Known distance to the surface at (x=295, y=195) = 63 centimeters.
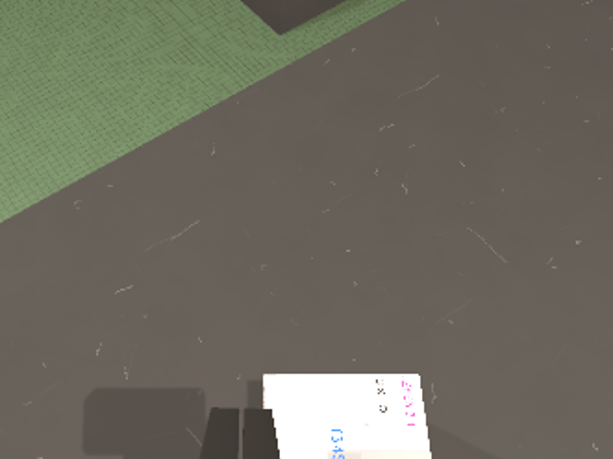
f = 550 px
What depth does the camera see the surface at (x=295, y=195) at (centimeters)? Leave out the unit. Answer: 63
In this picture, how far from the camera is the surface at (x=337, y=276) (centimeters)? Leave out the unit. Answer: 57.8
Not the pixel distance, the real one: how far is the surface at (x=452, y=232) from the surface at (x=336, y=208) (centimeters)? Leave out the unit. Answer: 12.8
